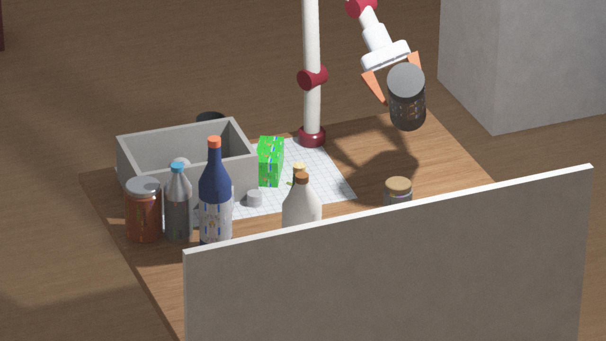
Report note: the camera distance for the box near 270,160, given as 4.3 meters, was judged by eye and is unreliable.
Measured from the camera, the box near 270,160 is 5.04 meters away.
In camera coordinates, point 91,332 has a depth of 5.89 meters.
